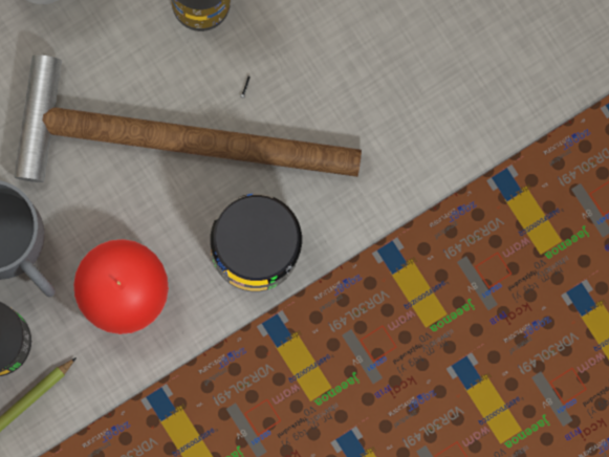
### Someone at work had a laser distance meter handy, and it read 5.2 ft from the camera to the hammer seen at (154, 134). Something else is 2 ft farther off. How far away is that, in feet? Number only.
7.2

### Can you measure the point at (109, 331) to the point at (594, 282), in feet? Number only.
2.2

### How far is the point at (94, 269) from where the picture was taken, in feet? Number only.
5.1

